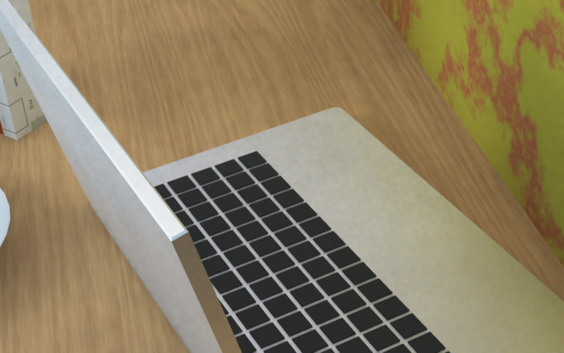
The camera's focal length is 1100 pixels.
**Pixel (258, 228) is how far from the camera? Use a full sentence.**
The camera sees pixel (258, 228) at a depth of 74.2 centimeters.

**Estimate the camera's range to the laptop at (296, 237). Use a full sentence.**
The range from the camera to the laptop at (296, 237) is 73.1 centimeters.

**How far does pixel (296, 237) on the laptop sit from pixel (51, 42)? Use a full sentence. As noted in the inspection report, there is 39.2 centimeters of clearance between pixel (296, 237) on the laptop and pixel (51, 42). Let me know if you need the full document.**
The segment joining pixel (296, 237) on the laptop and pixel (51, 42) has a length of 39.2 centimeters.

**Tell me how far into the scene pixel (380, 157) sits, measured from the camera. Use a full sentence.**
Pixel (380, 157) sits 80.3 centimeters from the camera.

